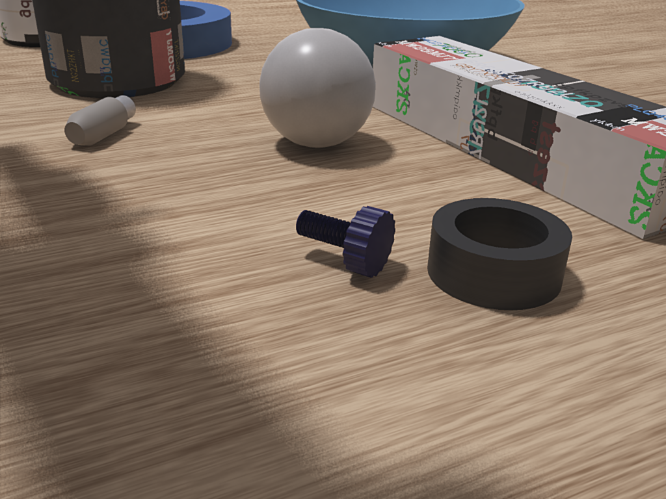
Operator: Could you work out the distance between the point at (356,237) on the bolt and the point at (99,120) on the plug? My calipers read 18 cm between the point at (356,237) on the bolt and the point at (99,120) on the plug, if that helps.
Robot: The direct distance between the point at (356,237) on the bolt and the point at (99,120) on the plug works out to 18 cm.
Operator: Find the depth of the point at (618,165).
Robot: The range from the camera to the point at (618,165) is 27.8 cm.
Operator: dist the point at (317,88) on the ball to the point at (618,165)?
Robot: Taking depth into account, the point at (317,88) on the ball and the point at (618,165) are 13.6 cm apart.
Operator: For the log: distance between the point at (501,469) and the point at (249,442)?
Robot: Measured in 3D, the distance from the point at (501,469) to the point at (249,442) is 6.2 cm.
